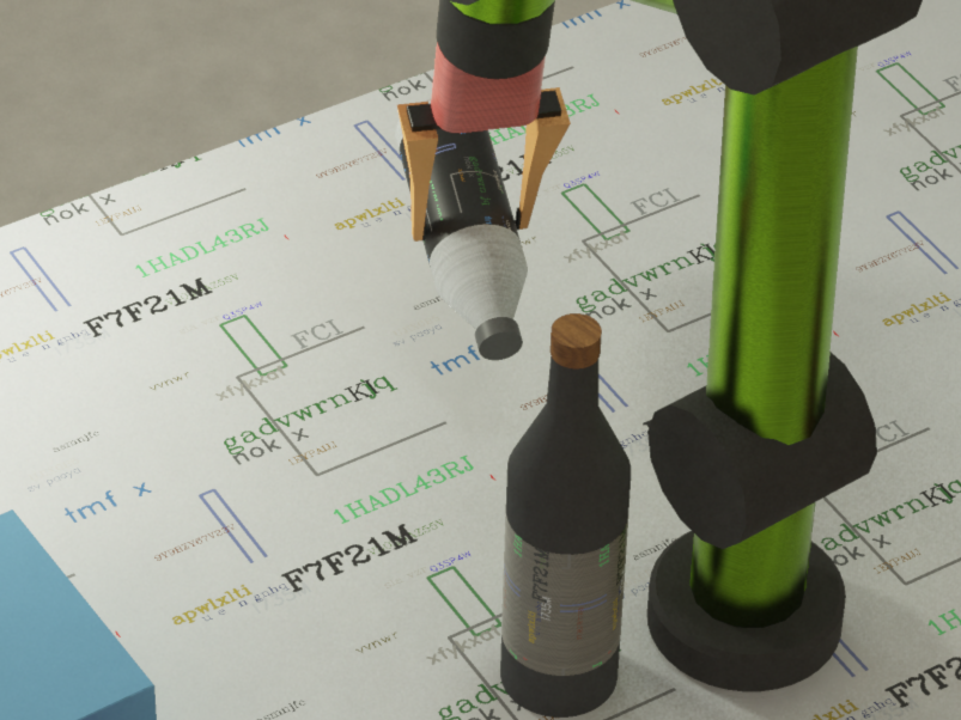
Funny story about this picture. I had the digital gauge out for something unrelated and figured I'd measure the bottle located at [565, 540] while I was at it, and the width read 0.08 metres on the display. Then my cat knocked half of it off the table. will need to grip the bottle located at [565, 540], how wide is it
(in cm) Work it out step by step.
True span ≈ 8.0 cm (your figure)
So the width is 8.0 cm.
